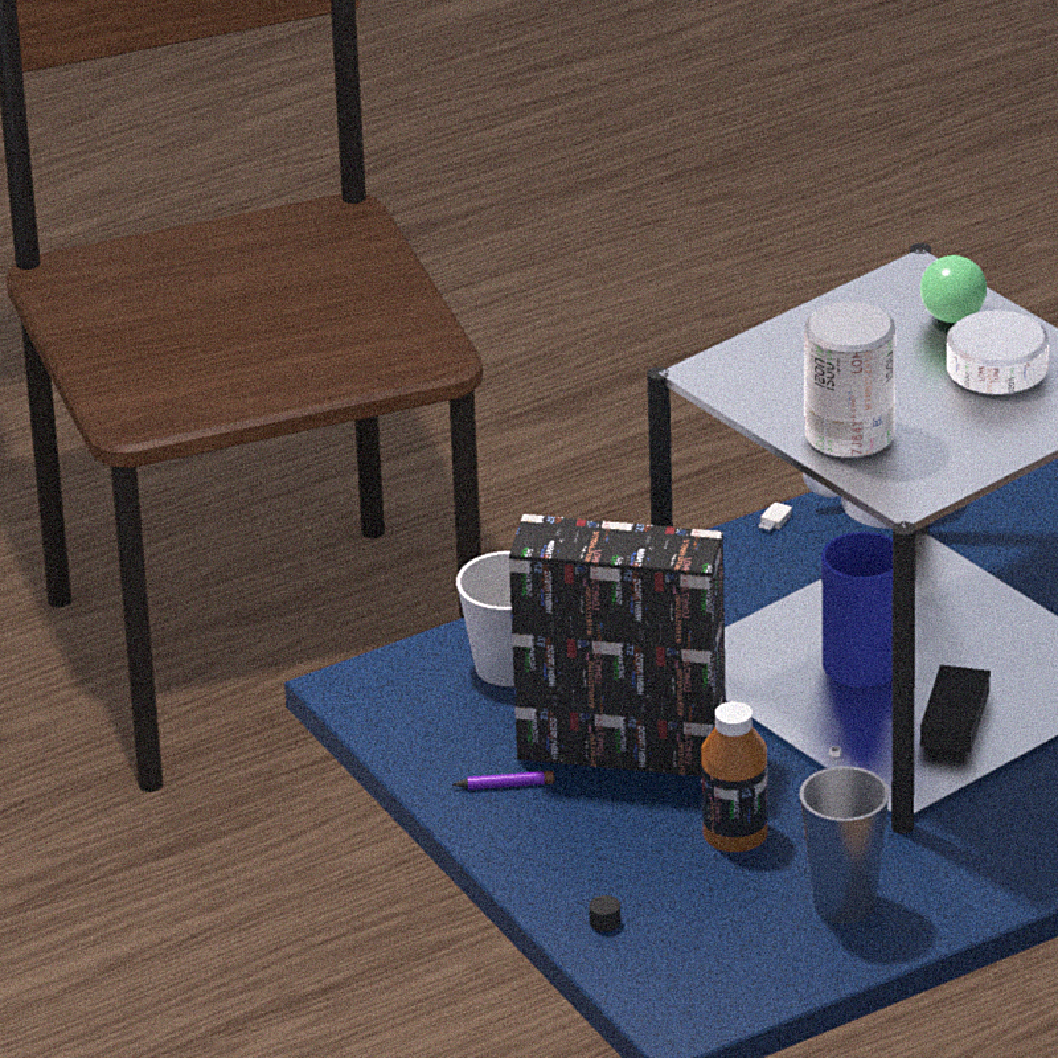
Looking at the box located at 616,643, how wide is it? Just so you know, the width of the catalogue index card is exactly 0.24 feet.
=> 0.6 feet
